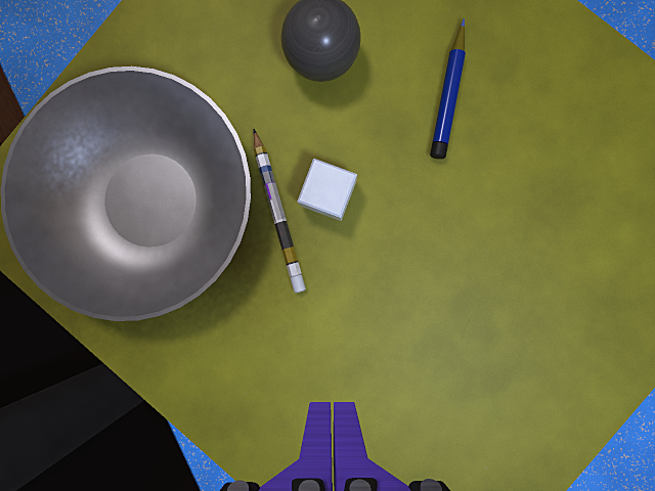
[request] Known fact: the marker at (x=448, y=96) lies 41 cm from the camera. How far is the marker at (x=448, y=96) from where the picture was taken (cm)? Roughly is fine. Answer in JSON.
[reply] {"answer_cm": 41}
